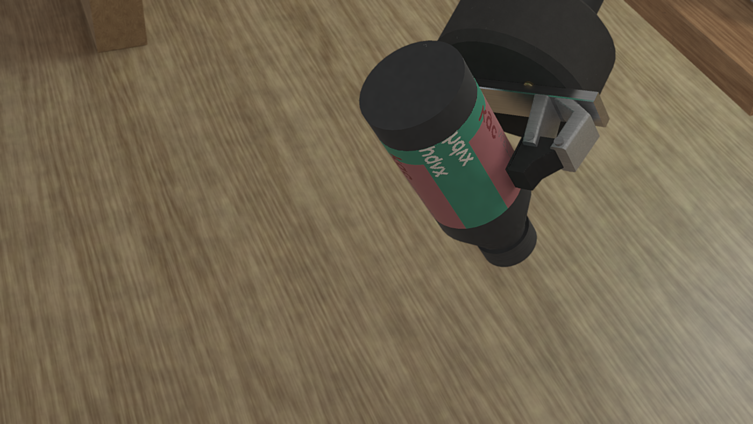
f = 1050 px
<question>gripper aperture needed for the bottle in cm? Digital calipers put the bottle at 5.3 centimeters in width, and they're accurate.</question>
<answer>5.3</answer>
